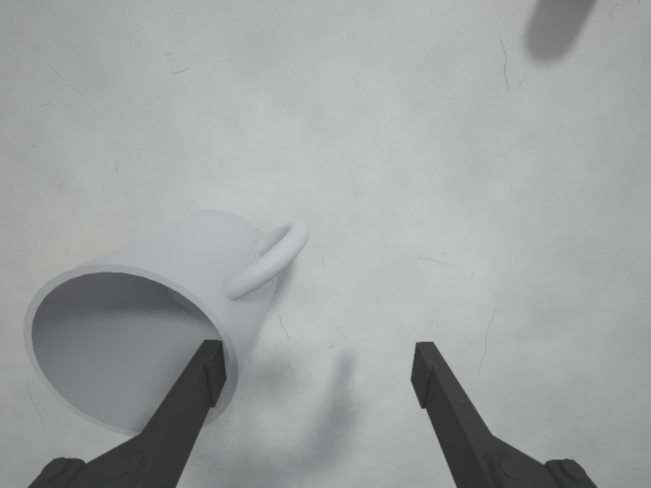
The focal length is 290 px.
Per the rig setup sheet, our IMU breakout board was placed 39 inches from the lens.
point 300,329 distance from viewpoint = 8 inches.
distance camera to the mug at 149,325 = 7 inches.
